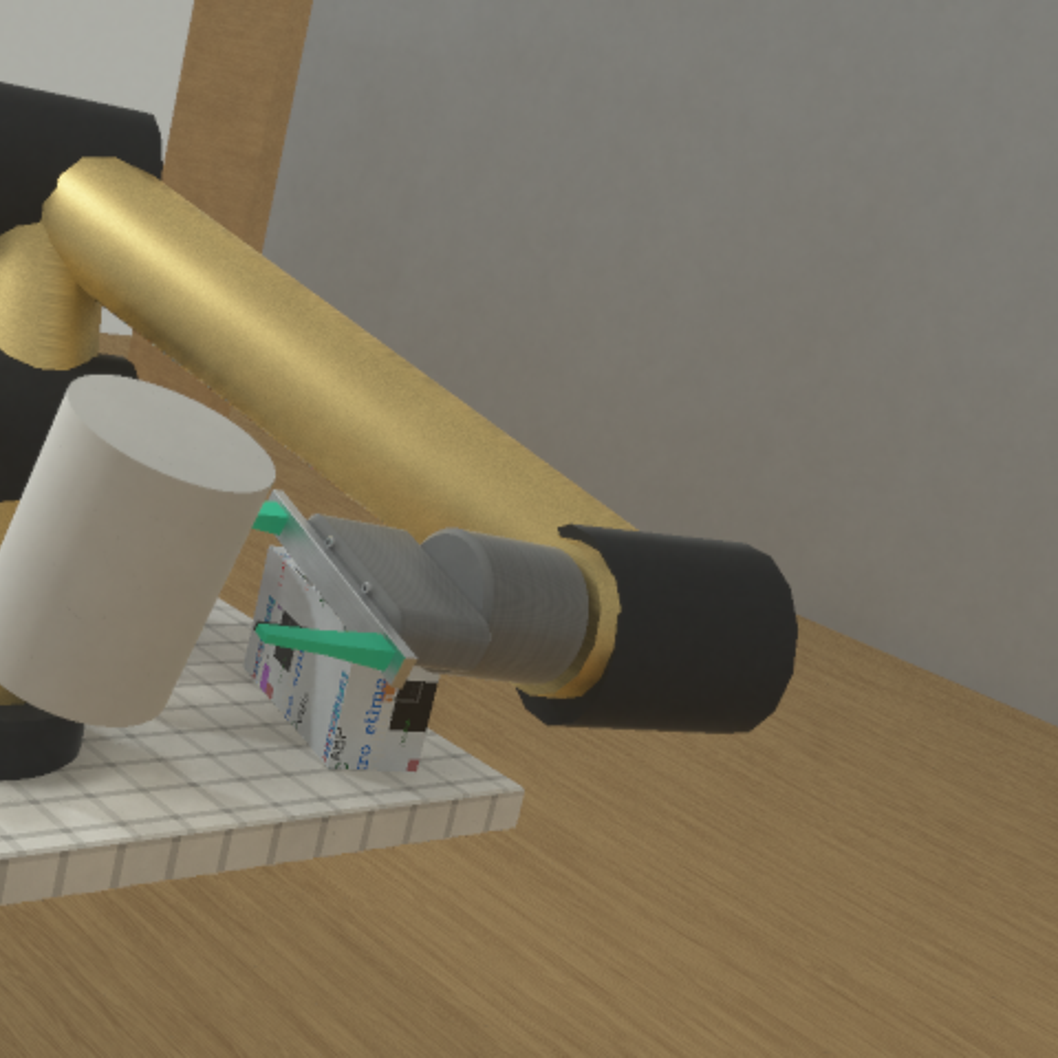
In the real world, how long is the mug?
~0.129 meters
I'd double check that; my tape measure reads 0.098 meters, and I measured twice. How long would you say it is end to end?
0.098 meters
